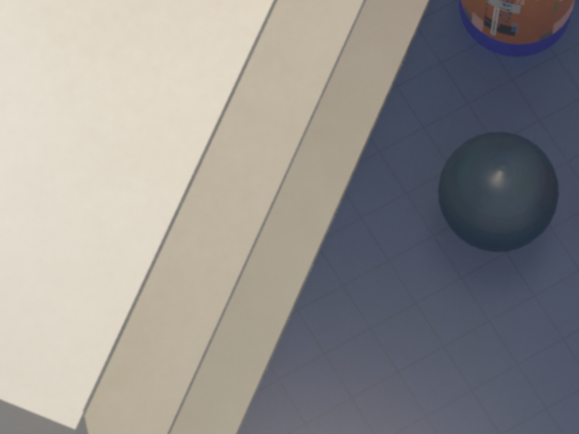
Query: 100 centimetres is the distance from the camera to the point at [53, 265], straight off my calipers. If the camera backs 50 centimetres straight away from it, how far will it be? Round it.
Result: That comes to 150 centimetres.
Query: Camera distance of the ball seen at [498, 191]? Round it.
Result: Depth: 135 centimetres.
